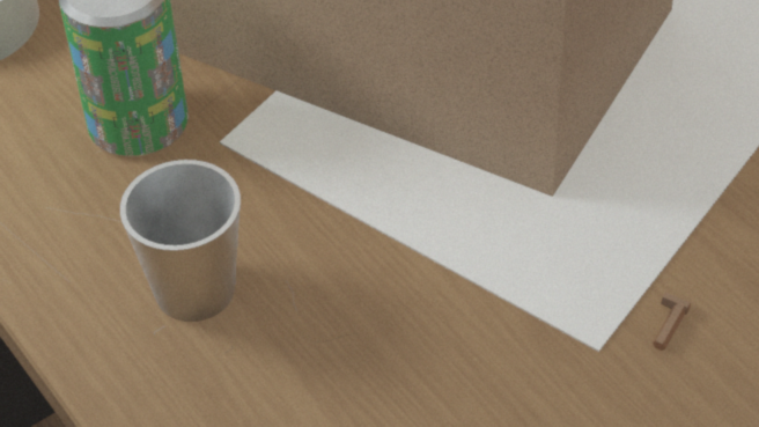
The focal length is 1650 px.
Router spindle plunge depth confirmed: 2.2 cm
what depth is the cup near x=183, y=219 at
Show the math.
True size ≈ 9.4 cm
Edge pixels: (180, 161), (180, 319)
Apparent size = 319 − 161 = 158 px
Depth = focal length × true size / apparent size = 1650 × 9.4 / 158 = 98.2 cm
